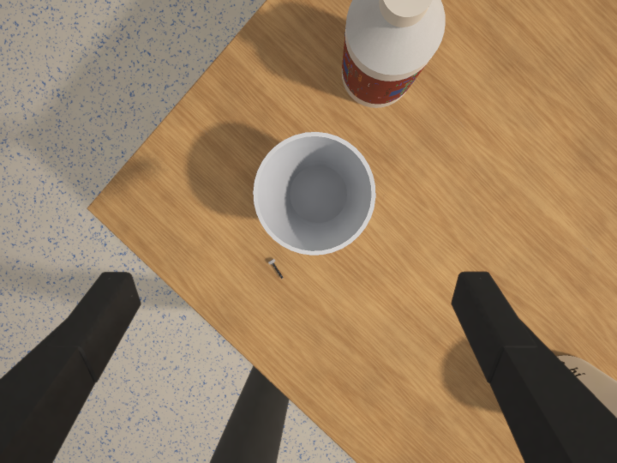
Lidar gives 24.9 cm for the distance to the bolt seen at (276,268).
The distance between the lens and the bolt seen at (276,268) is 24.9 cm.
